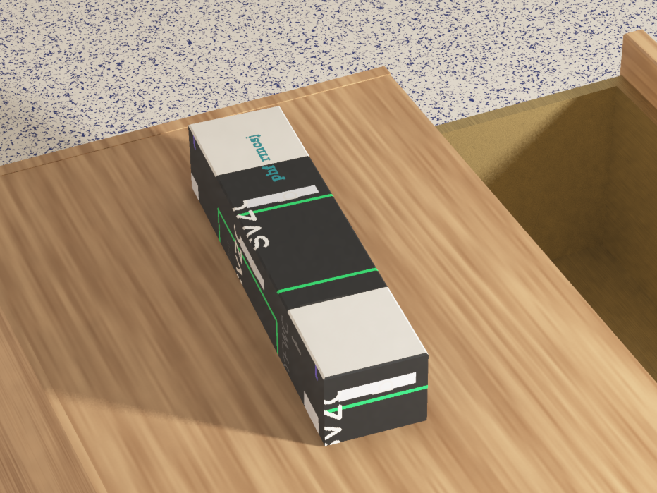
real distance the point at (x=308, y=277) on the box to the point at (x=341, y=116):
179 mm
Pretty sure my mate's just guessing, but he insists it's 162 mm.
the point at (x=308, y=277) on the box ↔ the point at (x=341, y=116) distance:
179 mm
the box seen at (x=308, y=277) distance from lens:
892 mm
